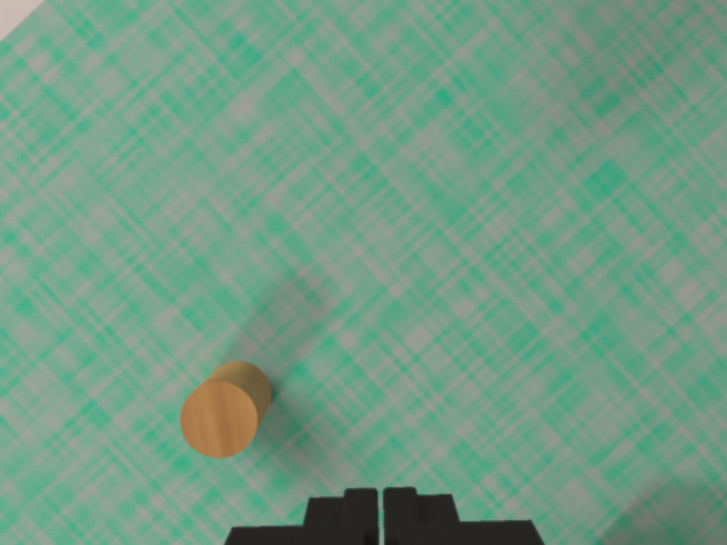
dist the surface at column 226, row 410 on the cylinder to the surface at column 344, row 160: 95 mm
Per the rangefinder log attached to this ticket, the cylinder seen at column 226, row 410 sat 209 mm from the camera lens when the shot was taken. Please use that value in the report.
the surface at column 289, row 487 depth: 247 mm
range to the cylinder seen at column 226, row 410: 209 mm
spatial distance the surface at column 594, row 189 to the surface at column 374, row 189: 79 mm
